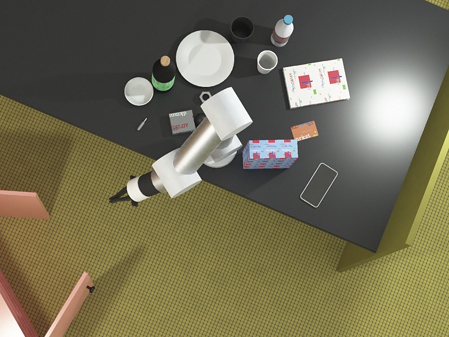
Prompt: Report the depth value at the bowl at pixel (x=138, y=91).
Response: About 3.86 m

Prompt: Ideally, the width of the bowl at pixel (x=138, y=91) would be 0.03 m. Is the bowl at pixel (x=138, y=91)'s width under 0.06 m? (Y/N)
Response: N

